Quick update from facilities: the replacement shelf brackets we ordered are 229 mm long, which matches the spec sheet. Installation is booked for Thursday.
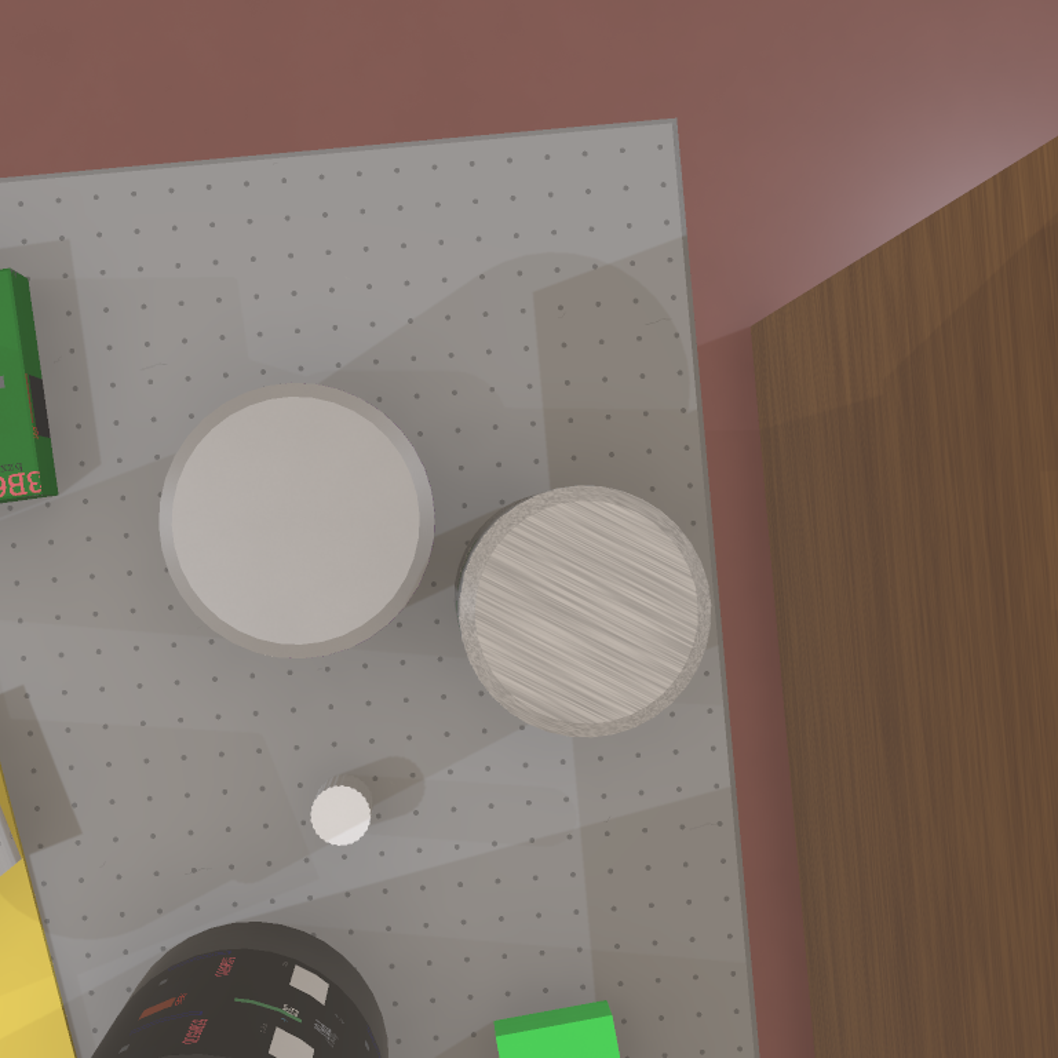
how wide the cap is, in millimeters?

18 mm

